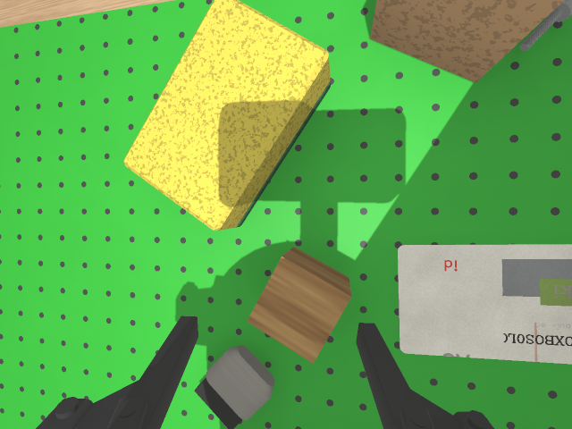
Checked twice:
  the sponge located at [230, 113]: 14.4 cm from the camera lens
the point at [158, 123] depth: 15.2 cm
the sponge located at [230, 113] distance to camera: 14.4 cm
